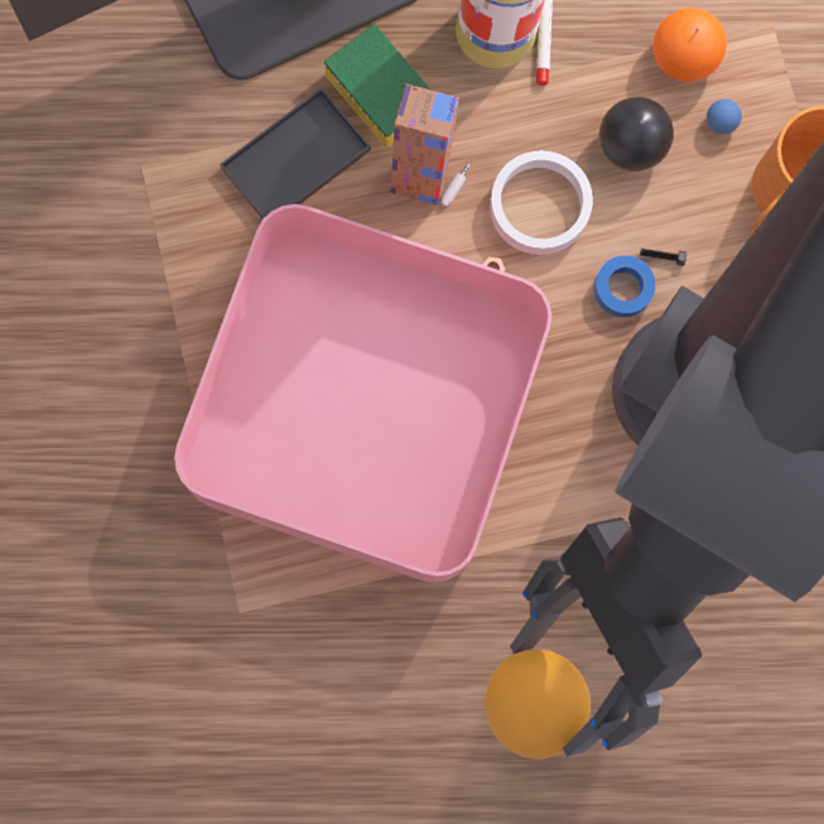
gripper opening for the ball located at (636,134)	0.07 metres.
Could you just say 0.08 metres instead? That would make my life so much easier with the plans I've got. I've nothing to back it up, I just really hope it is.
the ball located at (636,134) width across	0.07 metres.
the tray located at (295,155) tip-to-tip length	0.12 metres.
